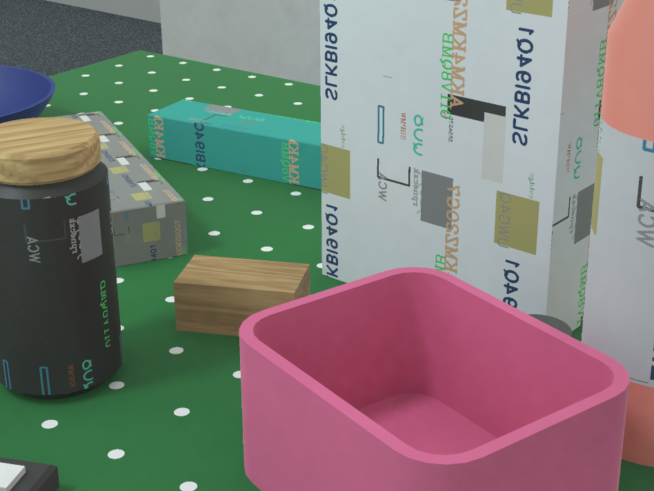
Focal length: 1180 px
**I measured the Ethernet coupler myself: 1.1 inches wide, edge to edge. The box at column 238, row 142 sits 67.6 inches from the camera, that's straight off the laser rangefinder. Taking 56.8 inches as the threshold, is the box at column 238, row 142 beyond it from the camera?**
yes

